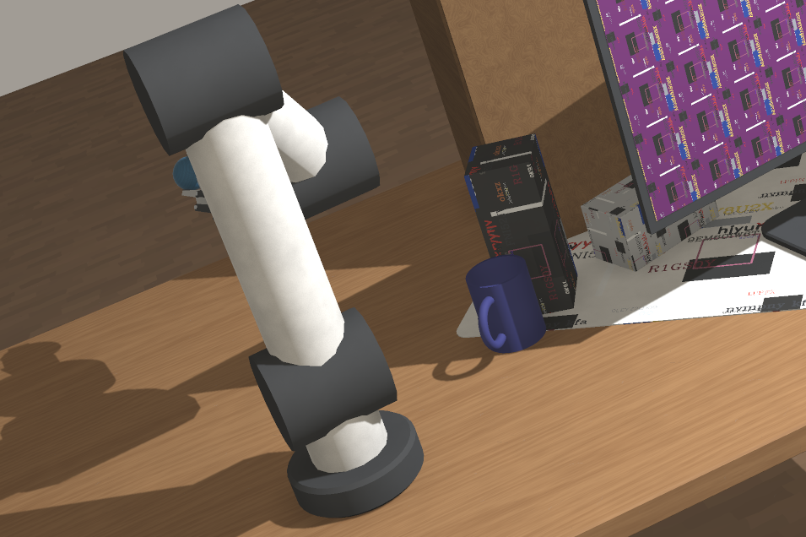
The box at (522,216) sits 1.65 m from the camera.
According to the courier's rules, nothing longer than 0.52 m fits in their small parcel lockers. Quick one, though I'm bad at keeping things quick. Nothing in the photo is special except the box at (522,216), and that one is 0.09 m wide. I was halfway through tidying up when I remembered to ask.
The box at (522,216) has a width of 0.09 m.
